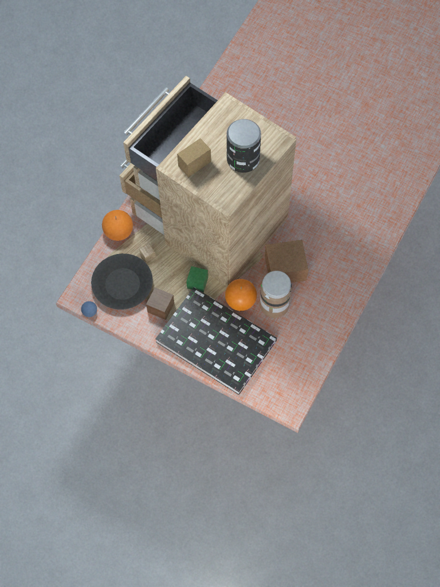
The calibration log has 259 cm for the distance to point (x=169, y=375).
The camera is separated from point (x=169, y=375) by 259 cm.
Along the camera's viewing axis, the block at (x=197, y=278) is 206 cm out.
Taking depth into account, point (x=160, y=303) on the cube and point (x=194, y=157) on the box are 35 cm apart.
